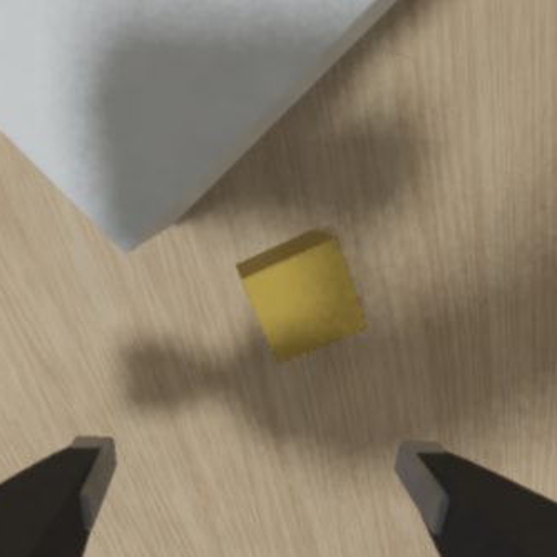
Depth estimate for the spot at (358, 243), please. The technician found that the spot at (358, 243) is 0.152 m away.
0.152 m
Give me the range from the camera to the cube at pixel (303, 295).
0.12 m
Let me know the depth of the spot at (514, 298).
0.167 m
